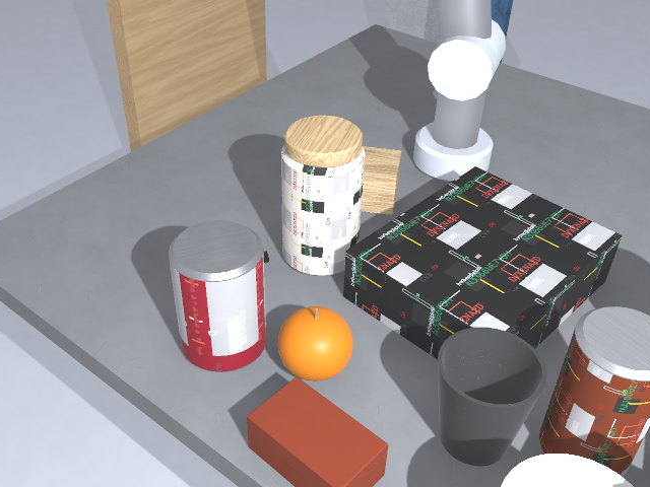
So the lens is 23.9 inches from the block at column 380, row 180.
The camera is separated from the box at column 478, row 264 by 20 inches.
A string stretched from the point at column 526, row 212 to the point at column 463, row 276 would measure 3.7 inches.
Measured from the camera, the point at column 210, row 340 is 18.2 inches away.
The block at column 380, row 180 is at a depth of 23.9 inches.
